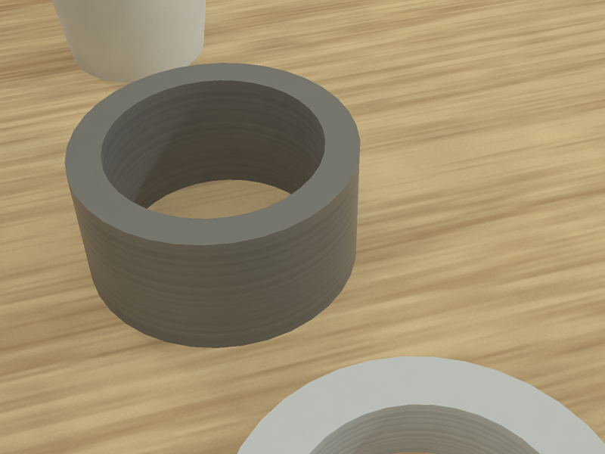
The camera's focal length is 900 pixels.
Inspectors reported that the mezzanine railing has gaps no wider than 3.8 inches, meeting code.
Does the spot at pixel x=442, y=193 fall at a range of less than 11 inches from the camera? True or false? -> false
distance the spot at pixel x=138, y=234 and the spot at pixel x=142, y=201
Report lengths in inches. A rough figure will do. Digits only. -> 3
